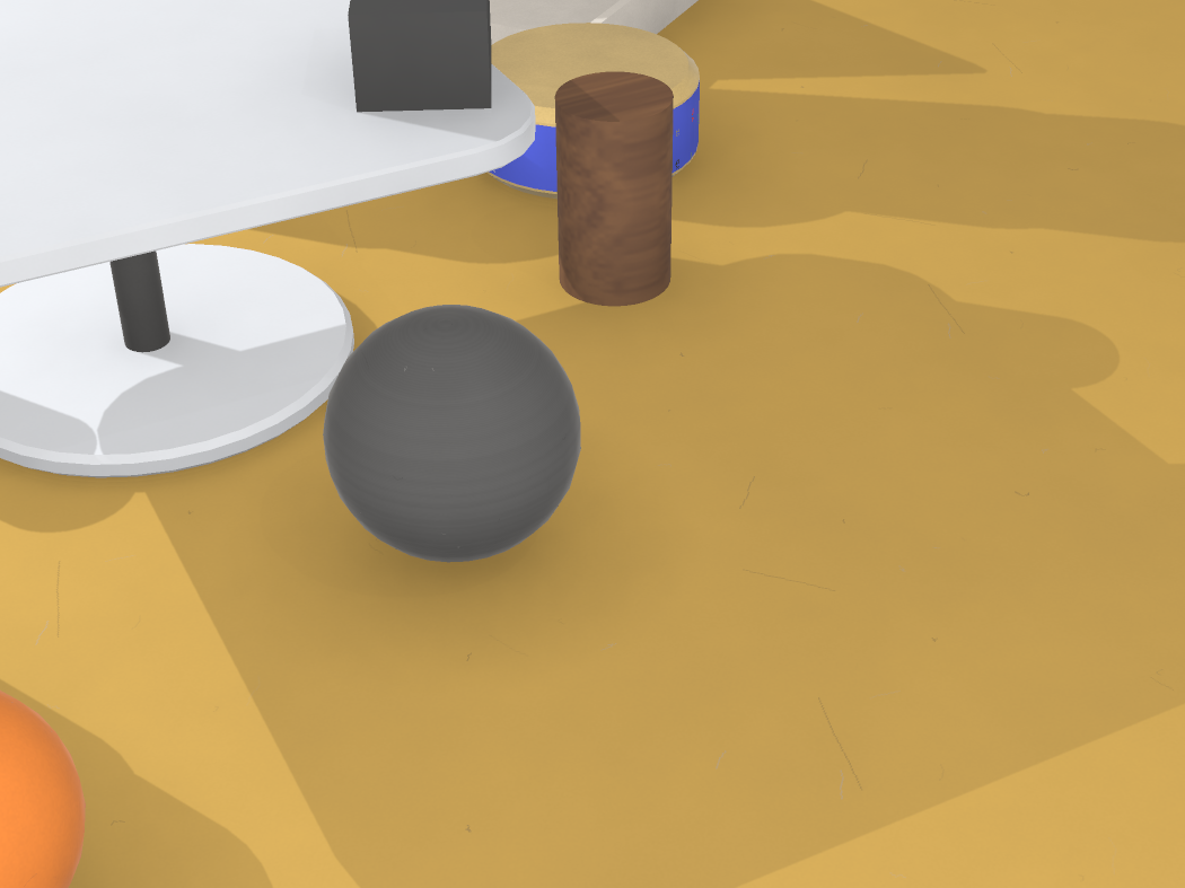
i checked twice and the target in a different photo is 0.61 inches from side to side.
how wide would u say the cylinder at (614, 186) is 1.4 inches.
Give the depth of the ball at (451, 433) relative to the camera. 17.9 inches.
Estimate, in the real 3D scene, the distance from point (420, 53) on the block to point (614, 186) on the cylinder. 4 inches.
